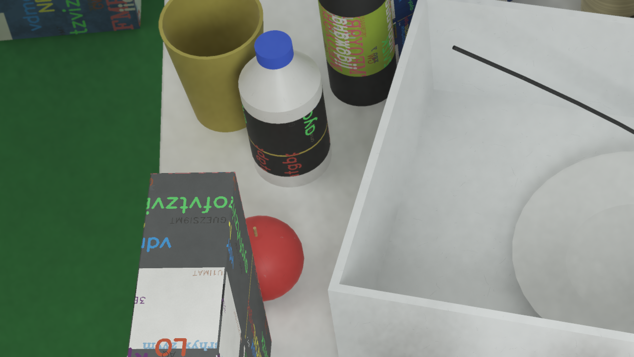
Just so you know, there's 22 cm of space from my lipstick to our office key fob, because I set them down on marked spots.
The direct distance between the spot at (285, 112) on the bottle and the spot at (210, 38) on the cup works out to 15 cm.
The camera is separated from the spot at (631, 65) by 155 cm.
